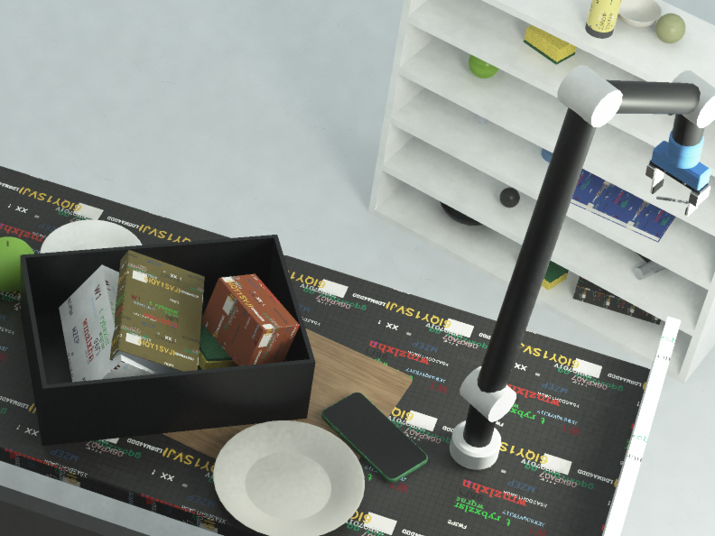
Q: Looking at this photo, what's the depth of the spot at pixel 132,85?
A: The depth is 4.44 m.
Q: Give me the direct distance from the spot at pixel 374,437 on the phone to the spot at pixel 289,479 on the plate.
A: About 0.15 m apart.
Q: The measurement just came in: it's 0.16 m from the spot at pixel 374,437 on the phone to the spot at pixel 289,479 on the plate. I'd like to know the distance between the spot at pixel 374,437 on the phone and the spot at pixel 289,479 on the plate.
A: Straight line: 0.16 m.
